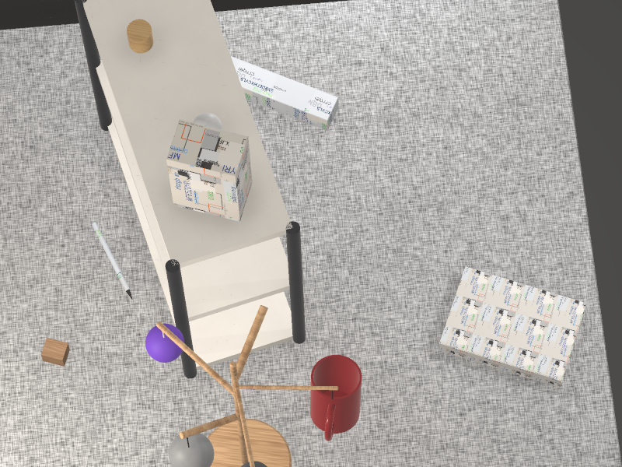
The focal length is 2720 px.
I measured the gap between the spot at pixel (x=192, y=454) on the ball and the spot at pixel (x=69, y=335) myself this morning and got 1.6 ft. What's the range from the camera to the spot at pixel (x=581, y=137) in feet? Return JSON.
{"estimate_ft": 20.6}
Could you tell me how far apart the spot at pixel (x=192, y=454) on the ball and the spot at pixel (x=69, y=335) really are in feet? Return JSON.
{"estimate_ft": 1.6}
